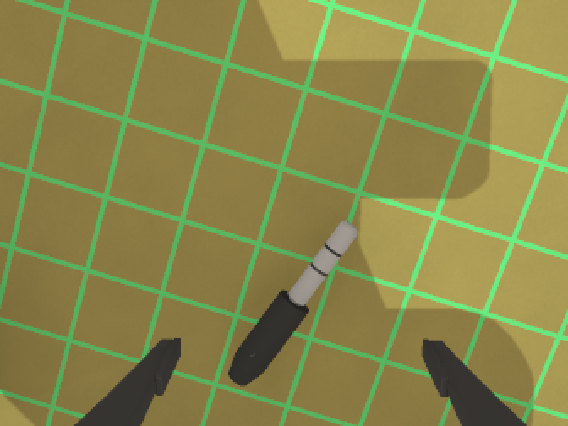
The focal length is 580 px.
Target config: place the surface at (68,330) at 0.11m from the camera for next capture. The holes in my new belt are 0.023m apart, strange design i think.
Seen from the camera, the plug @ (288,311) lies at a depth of 0.176m.
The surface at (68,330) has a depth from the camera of 0.193m.
